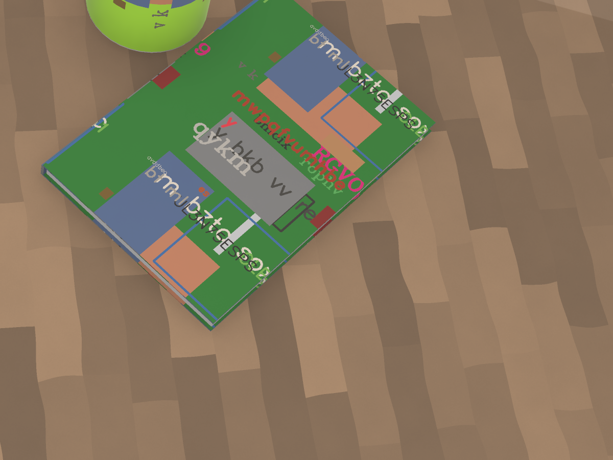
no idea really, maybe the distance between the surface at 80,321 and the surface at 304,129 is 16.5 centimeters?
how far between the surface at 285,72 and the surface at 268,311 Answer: They're about 15.5 centimeters apart.
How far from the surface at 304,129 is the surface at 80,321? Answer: 17.9 centimeters or so.
